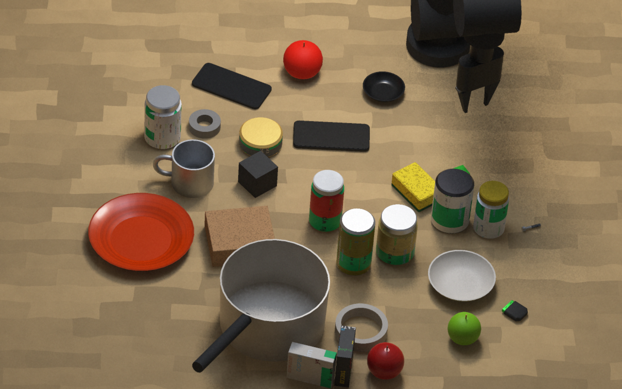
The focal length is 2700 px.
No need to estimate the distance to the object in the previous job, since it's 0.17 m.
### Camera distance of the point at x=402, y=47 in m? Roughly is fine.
5.5 m

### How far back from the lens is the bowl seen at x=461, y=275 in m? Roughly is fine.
5.1 m

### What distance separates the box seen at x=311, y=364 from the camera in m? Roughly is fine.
4.8 m

